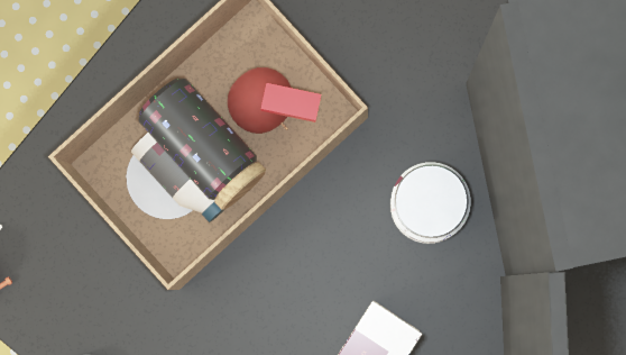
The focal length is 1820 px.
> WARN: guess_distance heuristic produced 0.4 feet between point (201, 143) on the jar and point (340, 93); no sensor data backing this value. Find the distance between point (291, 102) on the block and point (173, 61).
around 0.5 feet
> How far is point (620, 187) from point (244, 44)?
around 2.4 feet
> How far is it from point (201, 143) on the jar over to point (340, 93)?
around 0.7 feet
